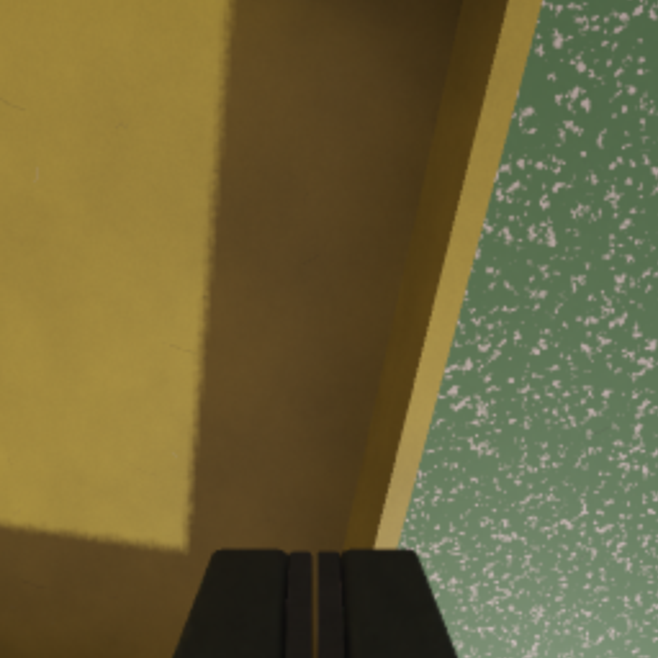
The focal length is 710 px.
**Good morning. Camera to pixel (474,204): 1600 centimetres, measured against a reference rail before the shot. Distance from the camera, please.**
About 15.4 centimetres, going by the photo. Is 1600 centimetres a typo?

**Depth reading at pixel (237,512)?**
roughly 24.9 centimetres

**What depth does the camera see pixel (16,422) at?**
roughly 23.7 centimetres

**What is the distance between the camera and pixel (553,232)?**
roughly 21.7 centimetres

